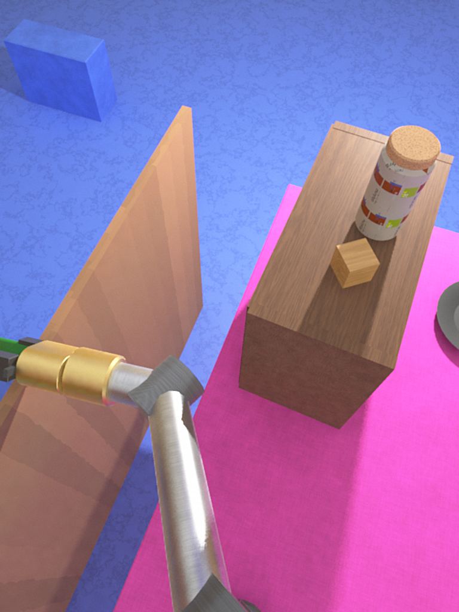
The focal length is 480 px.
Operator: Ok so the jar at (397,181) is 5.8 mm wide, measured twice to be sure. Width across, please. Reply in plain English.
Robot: It looks closer to 5.8 centimetres, so I'd double-check that 5.8 mm.
